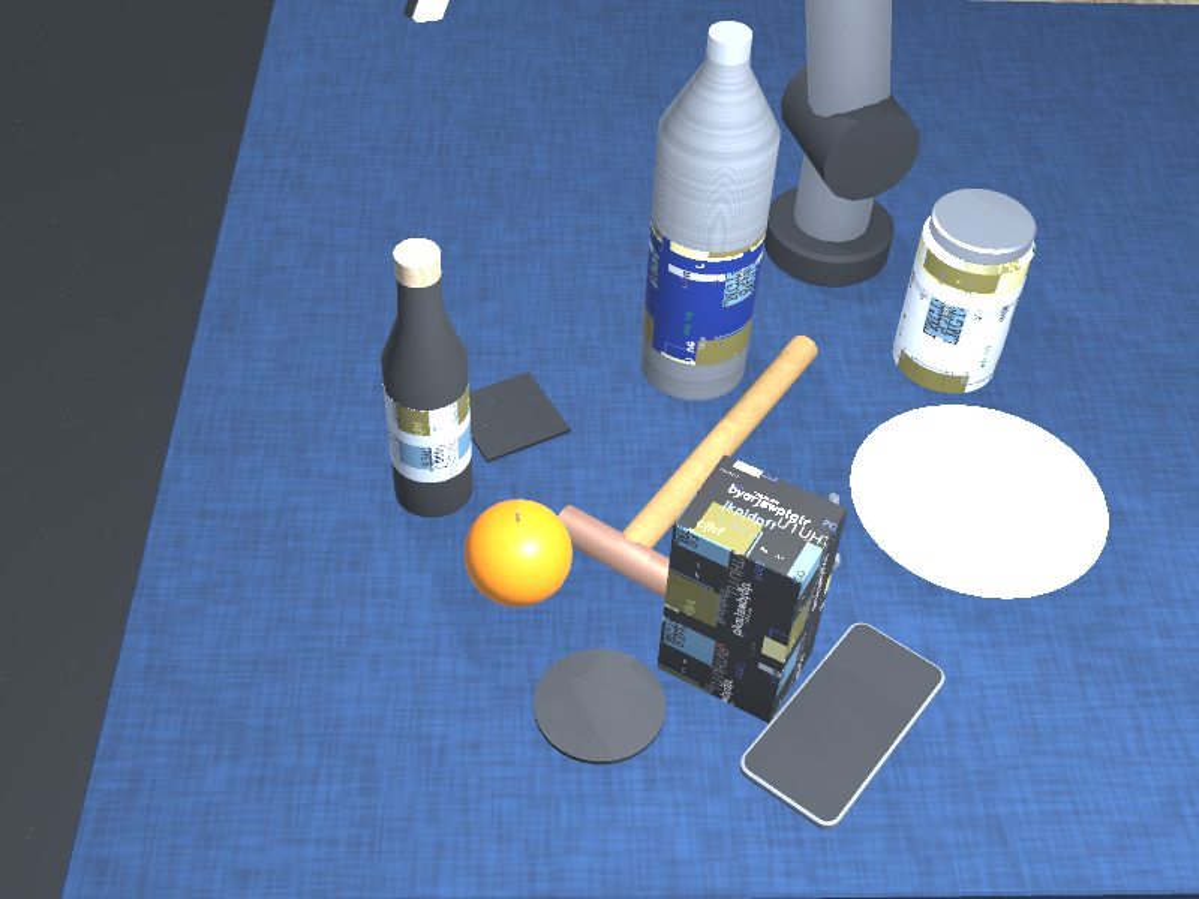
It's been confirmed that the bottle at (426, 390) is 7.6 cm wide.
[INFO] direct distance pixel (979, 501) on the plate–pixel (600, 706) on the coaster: 46.2 cm
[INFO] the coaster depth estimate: 128.4 cm
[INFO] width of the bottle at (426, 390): 7.6 cm
